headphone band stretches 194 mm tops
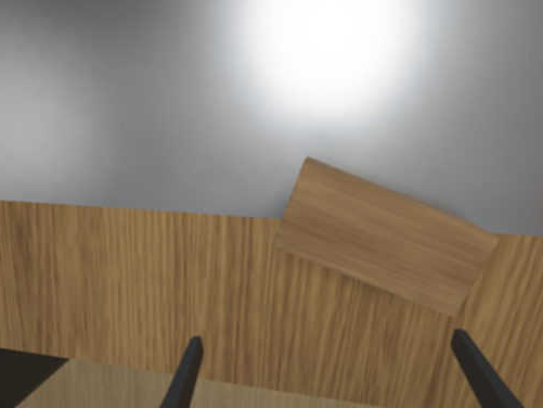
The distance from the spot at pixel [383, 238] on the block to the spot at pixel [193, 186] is 105 mm.
